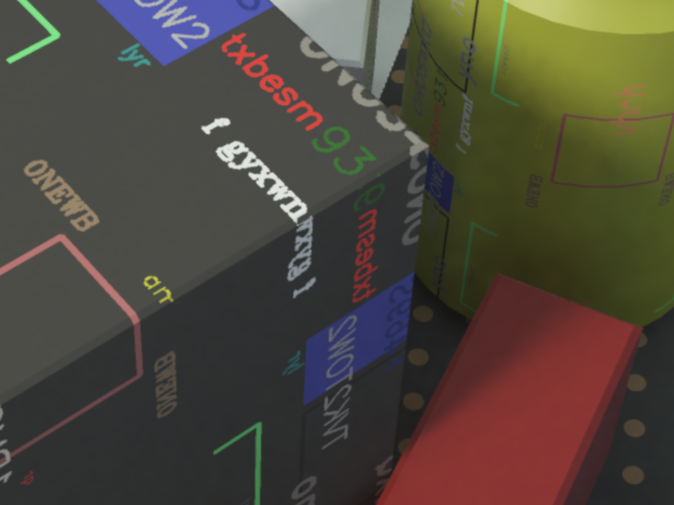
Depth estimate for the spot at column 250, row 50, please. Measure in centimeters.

Depth: 27.7 centimetres.

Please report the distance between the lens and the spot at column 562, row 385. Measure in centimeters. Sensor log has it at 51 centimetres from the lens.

The depth is 51 centimetres.

